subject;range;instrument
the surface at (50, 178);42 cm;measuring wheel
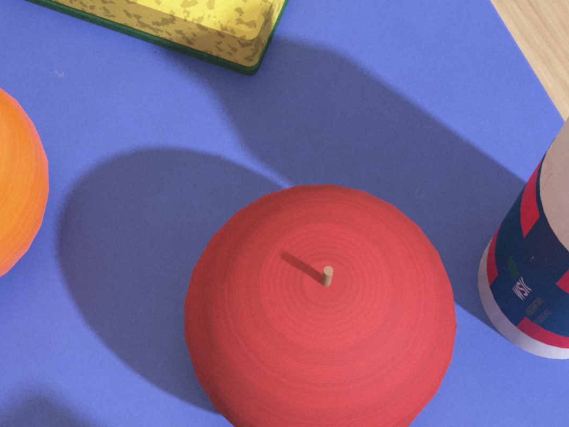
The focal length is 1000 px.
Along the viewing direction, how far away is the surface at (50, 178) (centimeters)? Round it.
That's 42 cm.
